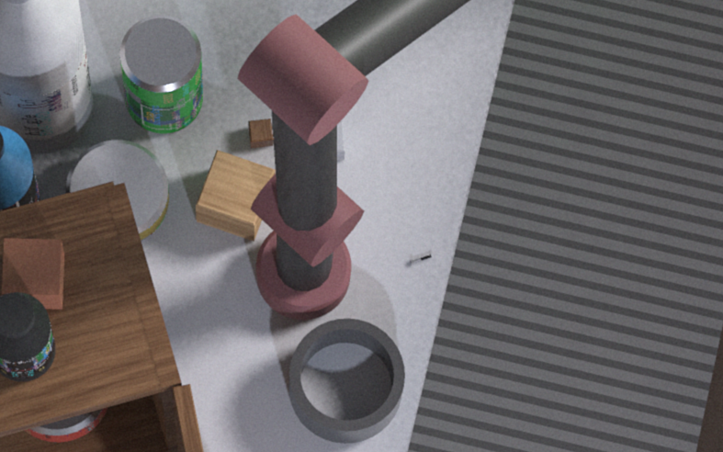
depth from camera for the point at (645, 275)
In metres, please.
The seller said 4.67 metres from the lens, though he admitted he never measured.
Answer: 3.43 metres
